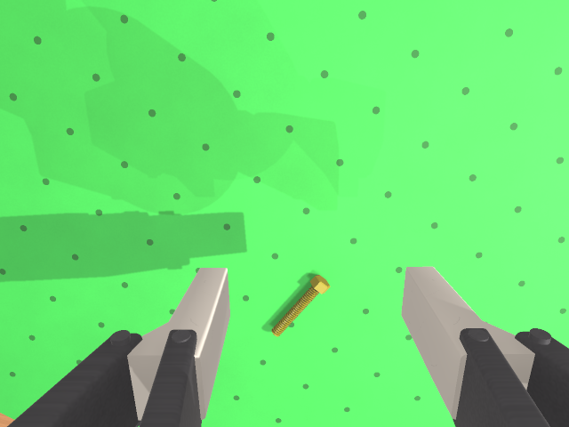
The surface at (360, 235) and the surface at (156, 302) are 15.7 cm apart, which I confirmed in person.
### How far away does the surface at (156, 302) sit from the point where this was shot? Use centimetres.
29 cm from the camera.

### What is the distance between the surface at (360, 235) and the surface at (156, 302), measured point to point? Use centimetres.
It comes to 15.7 cm.

